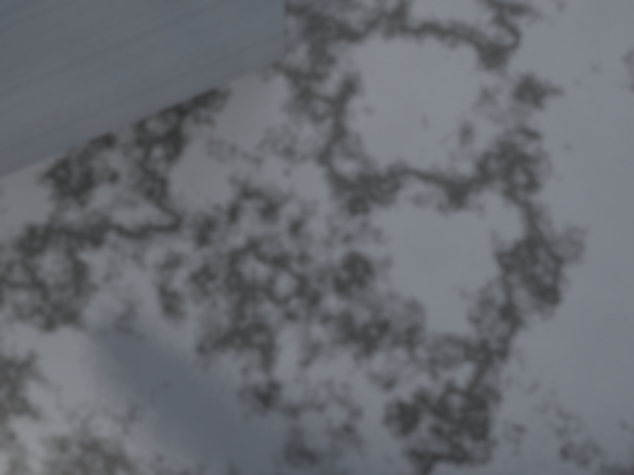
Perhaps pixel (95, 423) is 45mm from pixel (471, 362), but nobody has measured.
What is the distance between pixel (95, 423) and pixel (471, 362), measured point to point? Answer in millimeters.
Around 72mm
